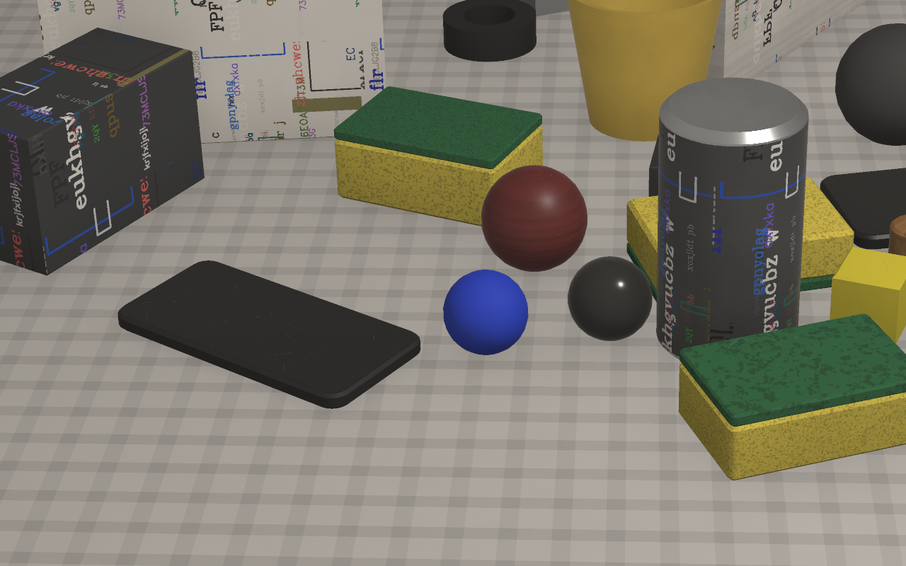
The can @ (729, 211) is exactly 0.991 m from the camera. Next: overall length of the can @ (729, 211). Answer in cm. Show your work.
Depth ≈ 99.1 cm (your figure)
Edges: (730, 339), (734, 78)
Size in the image = √((734 - 730)² + (339 - 78)²) = 261 px
Focal length ≈ 2190 px
True size = depth × size in the image / focal length = 99.1 × 261 / 2190 = 11.8 cm
